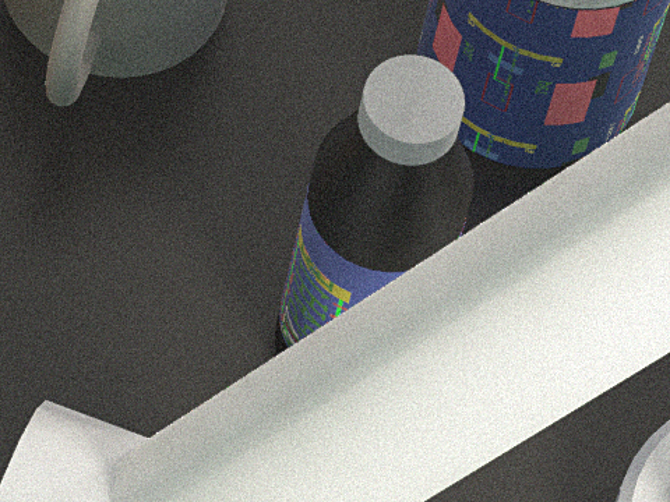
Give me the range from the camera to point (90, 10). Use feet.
about 5.5 feet
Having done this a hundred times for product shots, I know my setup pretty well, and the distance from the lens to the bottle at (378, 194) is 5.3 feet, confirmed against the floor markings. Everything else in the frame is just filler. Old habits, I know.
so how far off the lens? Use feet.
5.3 feet
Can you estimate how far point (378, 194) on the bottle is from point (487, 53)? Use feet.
about 0.4 feet
